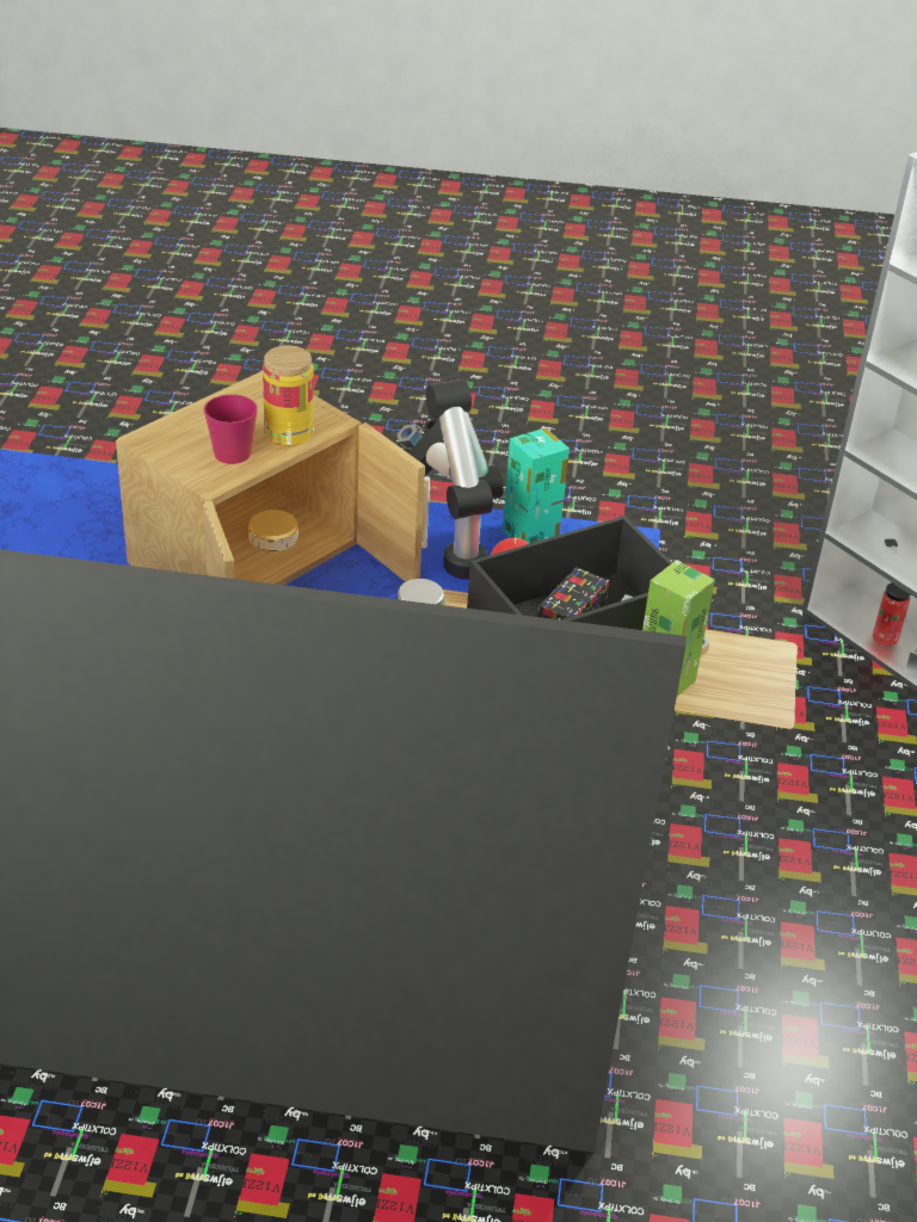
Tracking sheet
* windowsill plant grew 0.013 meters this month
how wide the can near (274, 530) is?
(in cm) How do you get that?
Distance ≈ 287.1 cm
Opposite edges: (248, 531), (297, 531)
Size in the image = 297 − 248 = 49 px
Focal length ≈ 1670 px
Real size = distance × size in the image ÷ focal length = 287.1 × 49 ÷ 1670 = 8.4 cm
